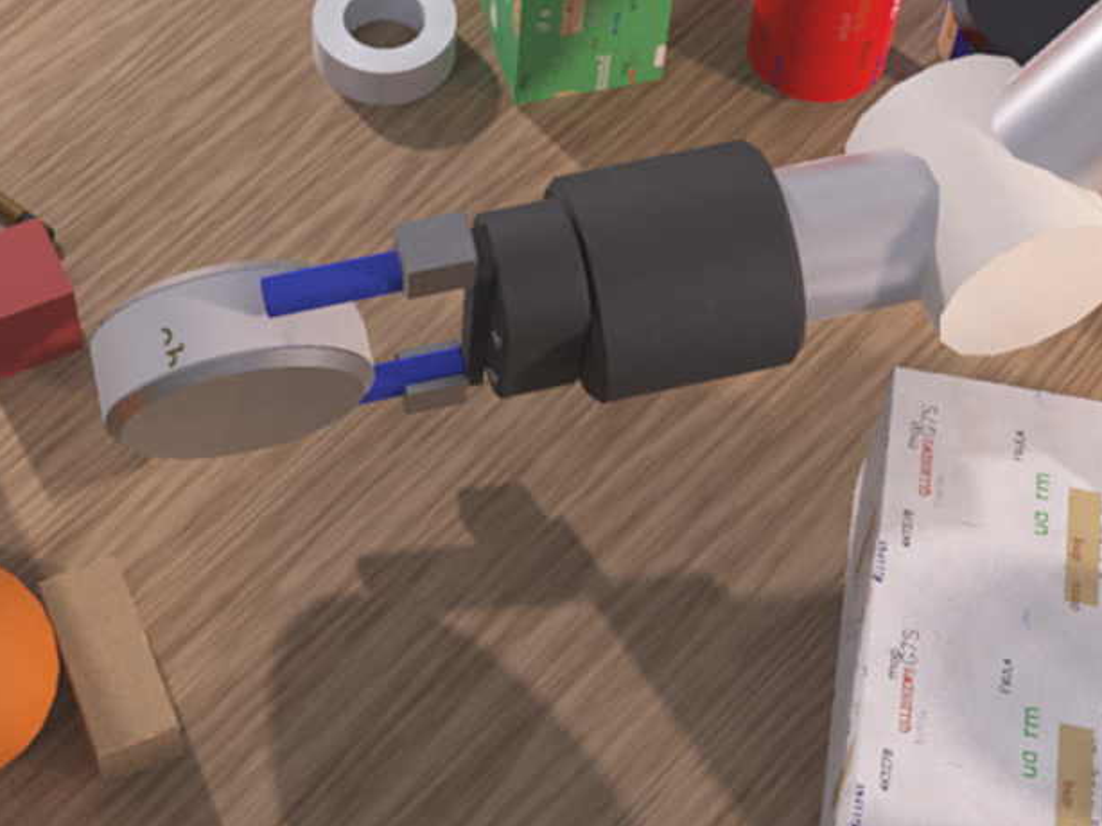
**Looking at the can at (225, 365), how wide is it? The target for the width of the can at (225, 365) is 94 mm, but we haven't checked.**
I'd put it at 83 mm.

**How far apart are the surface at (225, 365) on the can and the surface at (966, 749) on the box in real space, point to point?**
Around 236 mm, point to point.

